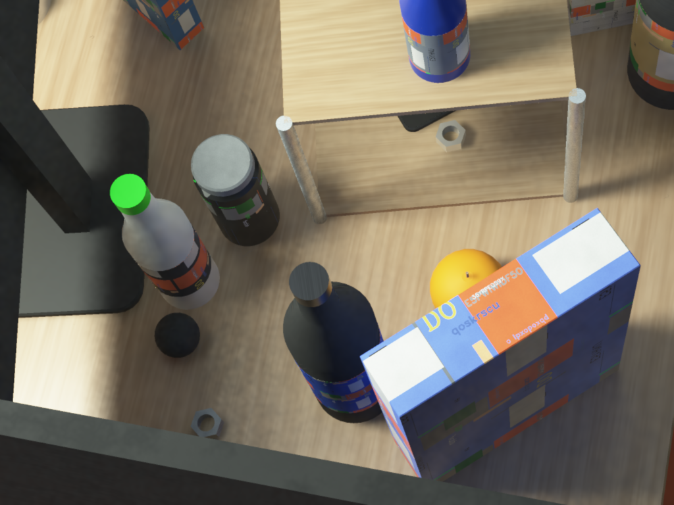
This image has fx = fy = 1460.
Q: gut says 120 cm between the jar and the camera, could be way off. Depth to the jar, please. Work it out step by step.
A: Physical size ≈ 5.9 cm
Endpoints: (206, 204), (264, 175)
Size in the image = √((264 − 206)² + (204 − 175)²) = 65 px
Depth = focal length × physical size ÷ size in the image = 1460 × 5.9 ÷ 65 = 132.5 cm
